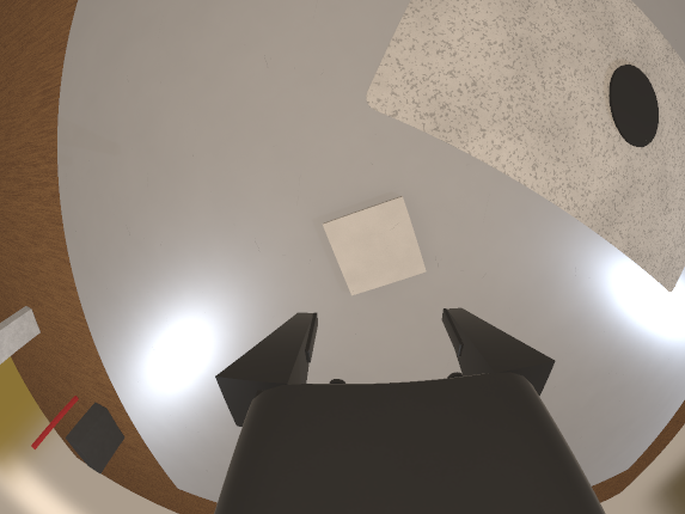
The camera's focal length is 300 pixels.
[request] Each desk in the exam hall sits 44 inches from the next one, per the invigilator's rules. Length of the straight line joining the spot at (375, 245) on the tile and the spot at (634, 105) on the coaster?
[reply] 12 inches
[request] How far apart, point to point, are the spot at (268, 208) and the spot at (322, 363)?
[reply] 6 inches
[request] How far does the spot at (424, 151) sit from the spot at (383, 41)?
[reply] 4 inches
